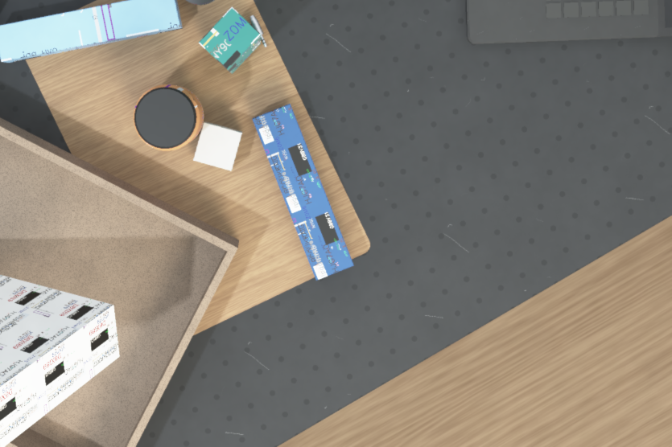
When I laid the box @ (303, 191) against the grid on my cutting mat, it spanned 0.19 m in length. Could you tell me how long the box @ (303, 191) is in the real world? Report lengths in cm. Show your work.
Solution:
Physical size = 19.0 cm (from the question)
There's nothing to calculate: the length is 19.0 cm.
